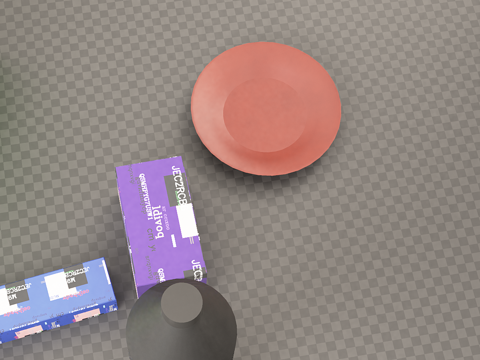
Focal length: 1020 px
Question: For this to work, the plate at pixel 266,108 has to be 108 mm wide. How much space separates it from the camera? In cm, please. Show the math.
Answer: Actual span ≈ 16.6 cm
Opposite edges: (191, 108), (341, 108)
Span in pixels = 341 − 191 = 150 px
Depth = focal length × actual span / span in pixels = 1020 × 16.6 / 150 = 112.9 cm
